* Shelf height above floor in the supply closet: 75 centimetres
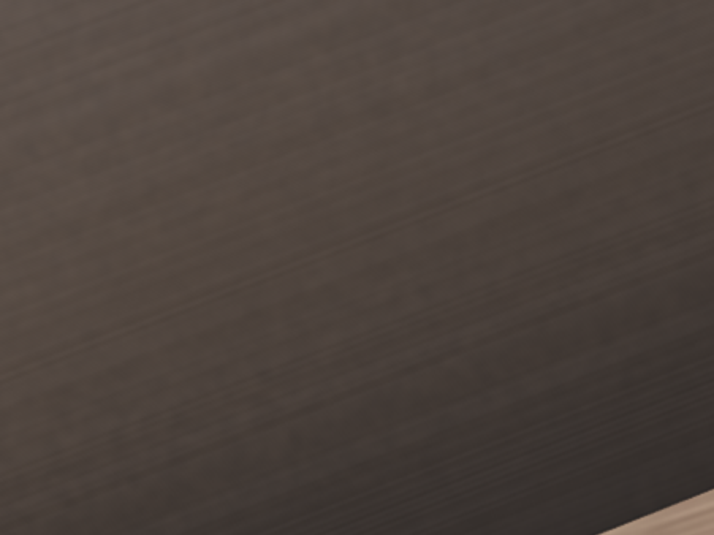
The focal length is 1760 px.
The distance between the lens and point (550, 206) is 23 centimetres.
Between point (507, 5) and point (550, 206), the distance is 3 centimetres.
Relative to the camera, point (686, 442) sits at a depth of 26 centimetres.
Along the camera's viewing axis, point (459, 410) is 24 centimetres out.
